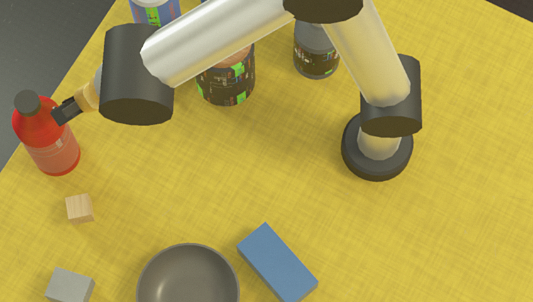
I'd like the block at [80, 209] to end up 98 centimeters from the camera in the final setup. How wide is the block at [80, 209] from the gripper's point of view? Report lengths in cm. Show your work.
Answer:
Distance ≈ 132.5 cm
Edge pixels: (67, 211), (92, 206)
Span in pixels = sqrt((92 - 67)^2 + (211 - 206)^2) = 25 px
Focal length ≈ 1020 px
Physical span = distance * span in pixels / focal length = 132.5 * 25 / 1020 = 3.2 cm
